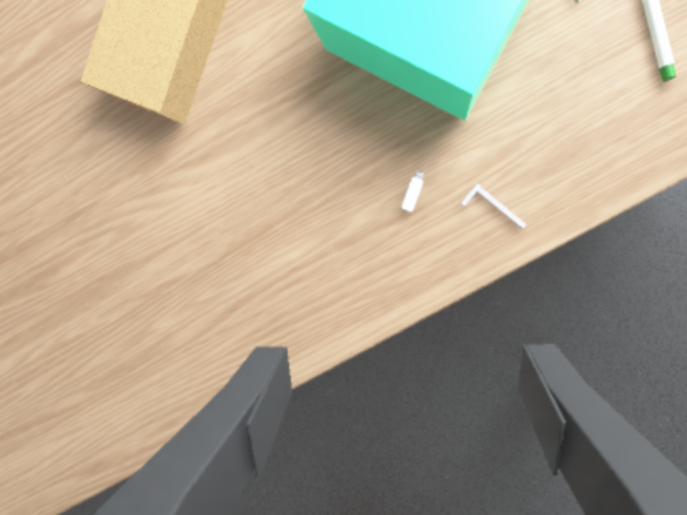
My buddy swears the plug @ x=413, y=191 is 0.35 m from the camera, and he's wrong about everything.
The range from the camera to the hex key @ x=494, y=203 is 0.36 m.
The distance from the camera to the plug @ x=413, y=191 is 0.37 m.
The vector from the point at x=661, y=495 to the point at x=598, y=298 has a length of 1.1 m.
